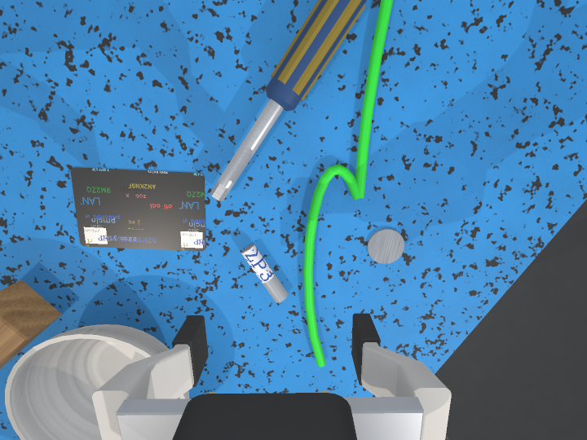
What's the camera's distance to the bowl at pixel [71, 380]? 0.224 meters
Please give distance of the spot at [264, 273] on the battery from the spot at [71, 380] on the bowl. 0.166 meters
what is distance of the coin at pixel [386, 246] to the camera 0.21 meters
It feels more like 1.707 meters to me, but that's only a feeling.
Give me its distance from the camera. 0.21 meters
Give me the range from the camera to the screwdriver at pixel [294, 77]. 0.165 meters
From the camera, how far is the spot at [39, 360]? 0.199 meters
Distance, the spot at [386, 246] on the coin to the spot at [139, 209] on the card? 0.169 meters
